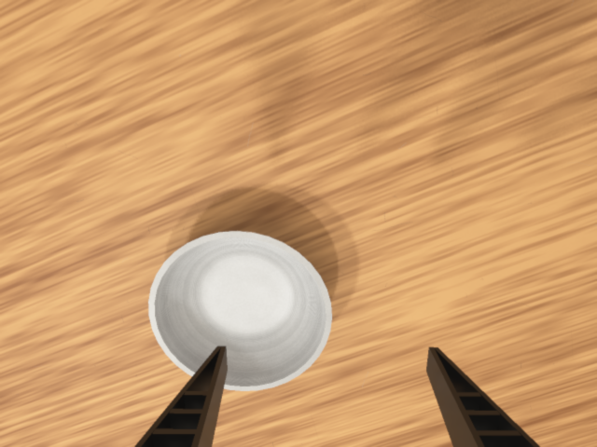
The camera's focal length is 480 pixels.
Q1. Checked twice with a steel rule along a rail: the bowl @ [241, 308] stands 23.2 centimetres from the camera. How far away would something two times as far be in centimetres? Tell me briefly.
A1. It works out to 46.4 cm.

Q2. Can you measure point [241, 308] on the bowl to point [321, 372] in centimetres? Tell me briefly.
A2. Straight line: 5.7 cm.

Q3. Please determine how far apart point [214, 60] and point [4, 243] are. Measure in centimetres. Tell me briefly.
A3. Straight line: 13.4 cm.

